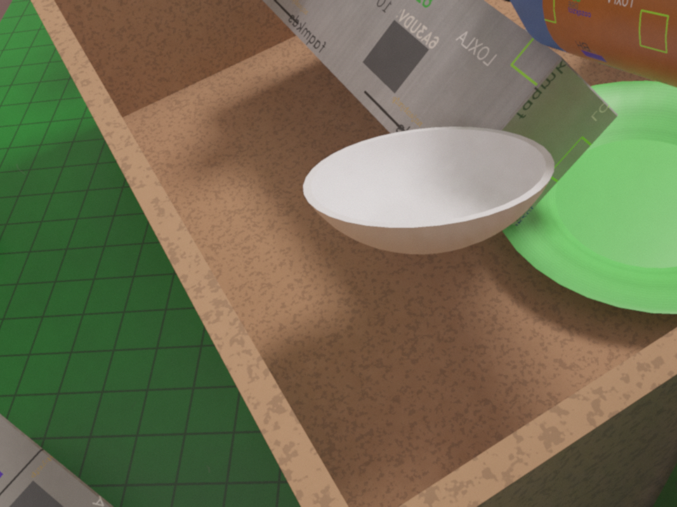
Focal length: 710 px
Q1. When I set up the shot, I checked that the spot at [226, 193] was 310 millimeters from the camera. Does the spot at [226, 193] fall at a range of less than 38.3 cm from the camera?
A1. yes

